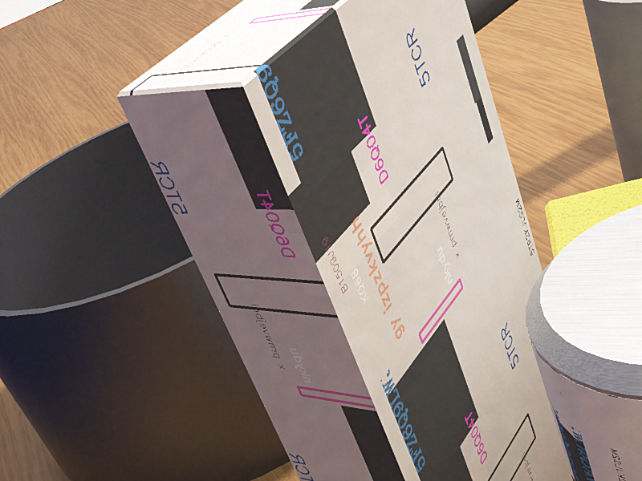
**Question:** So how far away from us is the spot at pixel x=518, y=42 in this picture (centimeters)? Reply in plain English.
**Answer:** Roughly 66.9 cm.

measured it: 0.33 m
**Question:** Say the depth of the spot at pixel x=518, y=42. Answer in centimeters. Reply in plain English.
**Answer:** 33 cm.

